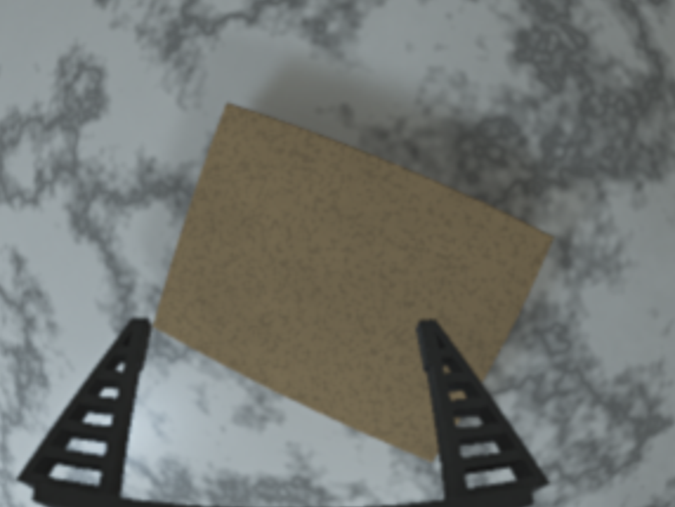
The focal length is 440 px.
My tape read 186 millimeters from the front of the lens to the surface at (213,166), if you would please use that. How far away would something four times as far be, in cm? 74.4 cm
